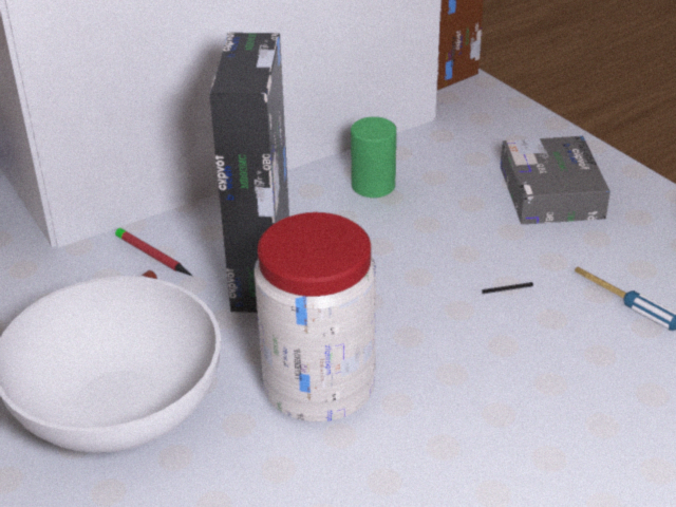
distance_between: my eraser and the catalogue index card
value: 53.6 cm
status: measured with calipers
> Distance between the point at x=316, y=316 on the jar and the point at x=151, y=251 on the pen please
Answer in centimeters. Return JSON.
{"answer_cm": 24.4}
